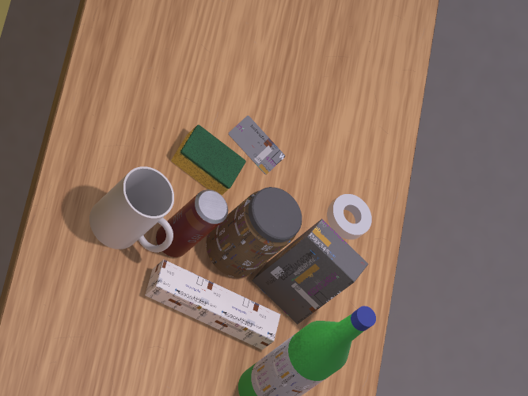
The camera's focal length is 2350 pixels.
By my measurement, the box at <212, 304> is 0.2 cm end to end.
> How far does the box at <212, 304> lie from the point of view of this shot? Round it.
I'd say 3.4m.
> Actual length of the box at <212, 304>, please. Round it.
About 0.2m, going by the photo. Is 0.2 cm a typo?
